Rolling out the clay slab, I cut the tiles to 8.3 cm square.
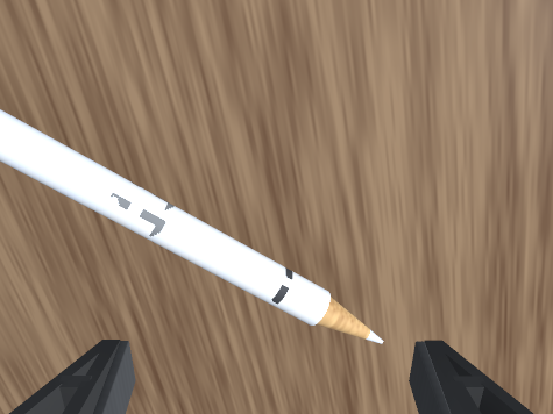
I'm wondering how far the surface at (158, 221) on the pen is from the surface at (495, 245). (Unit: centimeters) 6 cm
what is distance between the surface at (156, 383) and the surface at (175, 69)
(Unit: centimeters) 6.7 cm
